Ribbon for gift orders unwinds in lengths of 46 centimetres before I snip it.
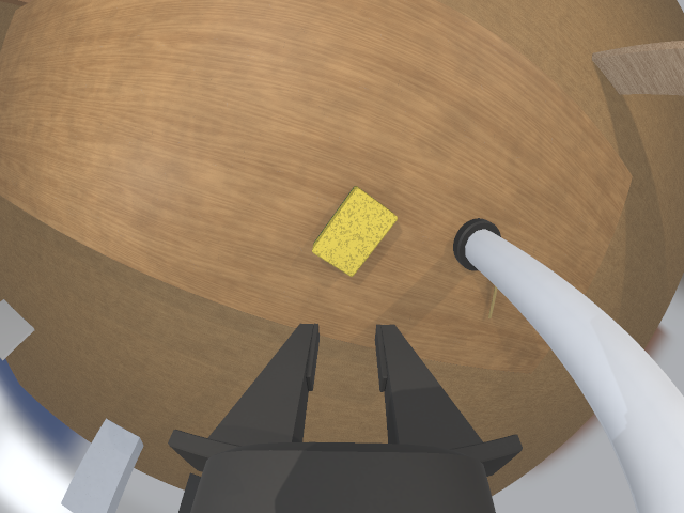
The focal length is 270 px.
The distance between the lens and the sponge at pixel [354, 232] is 37 centimetres.
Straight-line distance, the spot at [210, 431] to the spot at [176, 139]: 208 centimetres.
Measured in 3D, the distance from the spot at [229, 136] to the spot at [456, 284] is 45 centimetres.
